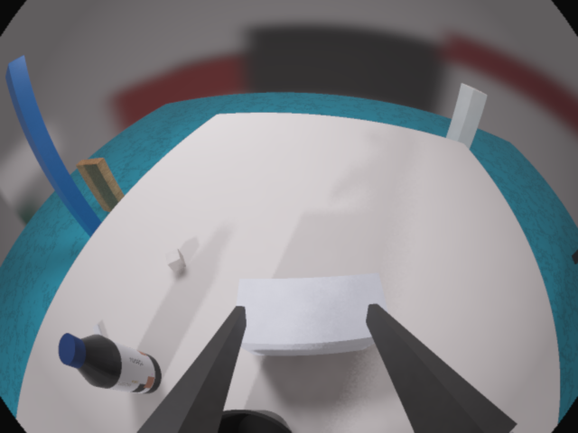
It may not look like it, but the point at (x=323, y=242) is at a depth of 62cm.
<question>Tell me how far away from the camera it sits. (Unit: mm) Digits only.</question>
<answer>620</answer>
